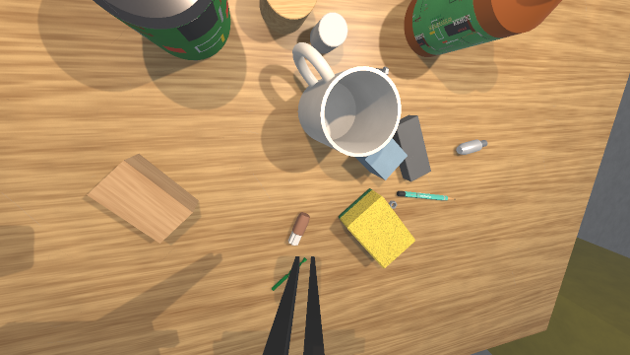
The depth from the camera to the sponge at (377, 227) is 12 inches.
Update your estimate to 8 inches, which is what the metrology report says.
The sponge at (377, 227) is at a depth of 8 inches.
